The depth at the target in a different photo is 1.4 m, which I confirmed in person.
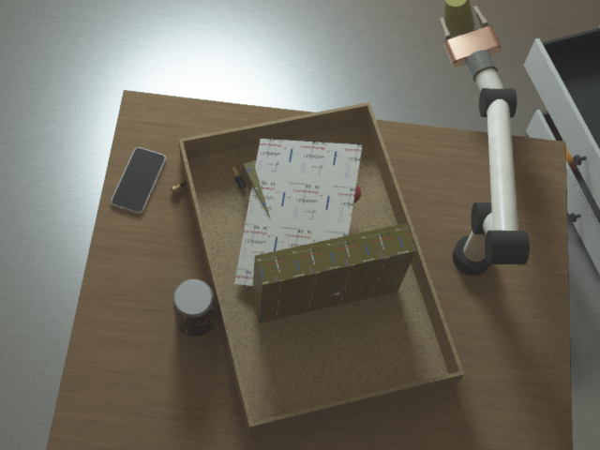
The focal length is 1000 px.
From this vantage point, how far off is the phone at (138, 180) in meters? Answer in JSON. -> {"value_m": 2.03}
